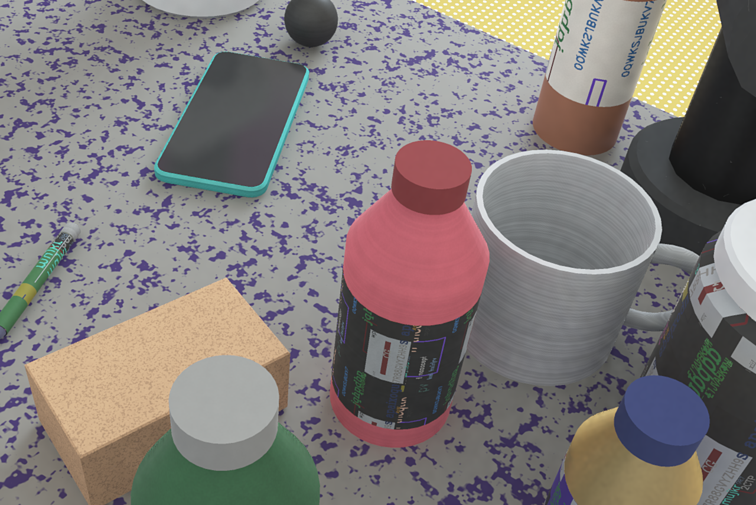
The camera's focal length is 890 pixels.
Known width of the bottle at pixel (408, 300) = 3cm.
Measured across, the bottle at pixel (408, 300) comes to 3cm.
